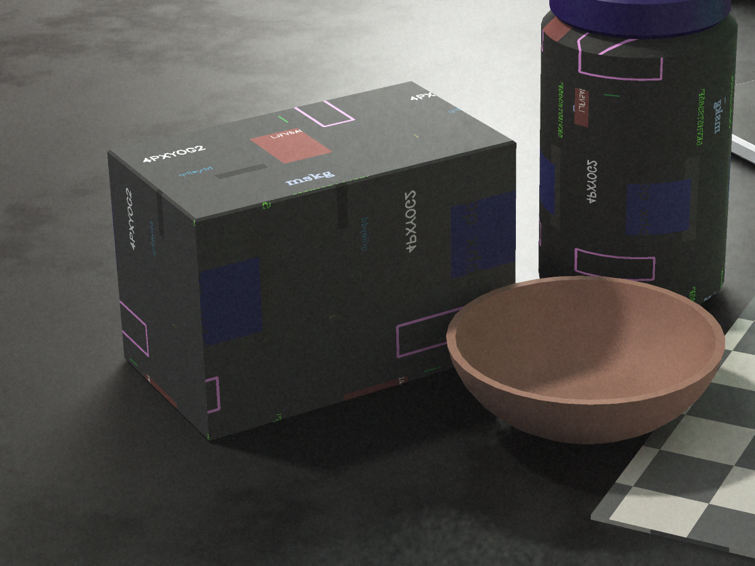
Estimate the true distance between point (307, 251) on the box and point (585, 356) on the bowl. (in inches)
4.2 in
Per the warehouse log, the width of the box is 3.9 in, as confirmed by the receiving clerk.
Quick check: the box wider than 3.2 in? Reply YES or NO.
YES
